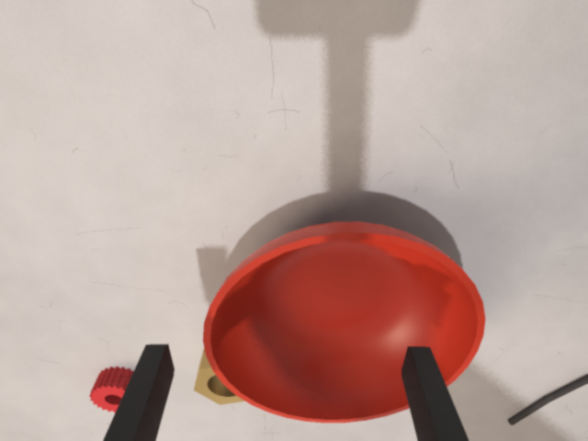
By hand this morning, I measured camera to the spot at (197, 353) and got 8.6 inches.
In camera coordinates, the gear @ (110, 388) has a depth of 8.4 inches.
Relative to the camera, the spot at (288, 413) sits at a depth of 7.5 inches.
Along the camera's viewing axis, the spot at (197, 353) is 8.6 inches out.
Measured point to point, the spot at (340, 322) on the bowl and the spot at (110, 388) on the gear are 5.1 inches apart.
